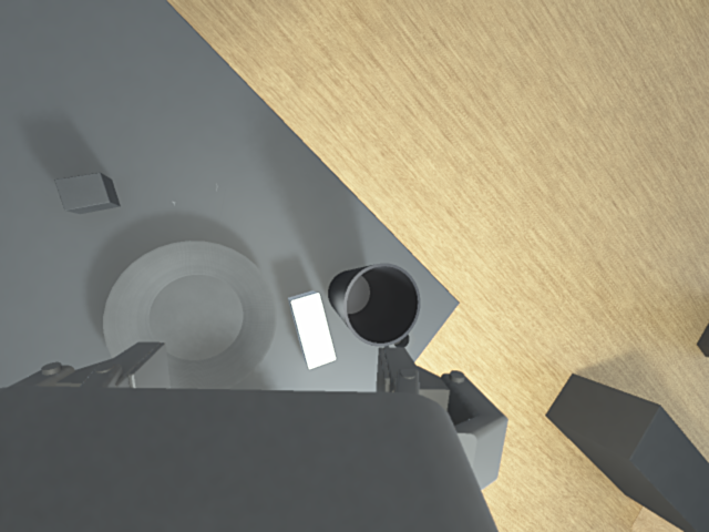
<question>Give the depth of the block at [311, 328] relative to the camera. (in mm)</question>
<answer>413 mm</answer>
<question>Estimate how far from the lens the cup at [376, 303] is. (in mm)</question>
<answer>445 mm</answer>
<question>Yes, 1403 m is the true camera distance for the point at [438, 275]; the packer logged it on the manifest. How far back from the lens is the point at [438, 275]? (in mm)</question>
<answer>It looks closer to 1403 mm, so I'd double-check that 1403 m.</answer>
